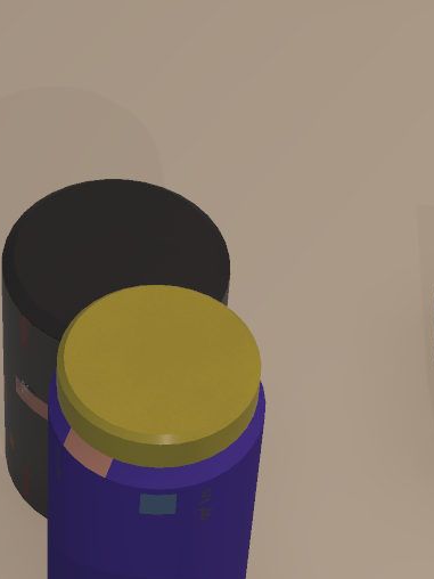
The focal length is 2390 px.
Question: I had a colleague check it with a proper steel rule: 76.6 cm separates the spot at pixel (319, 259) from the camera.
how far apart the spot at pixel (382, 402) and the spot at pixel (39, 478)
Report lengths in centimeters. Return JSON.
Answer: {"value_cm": 11.5}

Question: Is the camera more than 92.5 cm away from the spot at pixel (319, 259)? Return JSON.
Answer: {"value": false}

